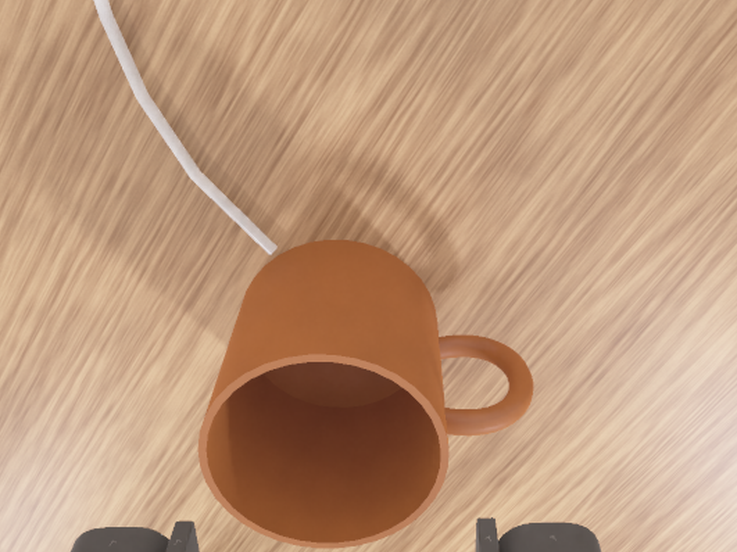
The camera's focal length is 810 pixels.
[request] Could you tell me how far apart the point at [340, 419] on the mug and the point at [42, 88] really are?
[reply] Close to 192 mm.
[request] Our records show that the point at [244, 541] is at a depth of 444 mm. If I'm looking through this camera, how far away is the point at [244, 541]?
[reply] 444 mm from the camera.
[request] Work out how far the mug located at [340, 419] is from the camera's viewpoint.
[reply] Depth: 386 mm.
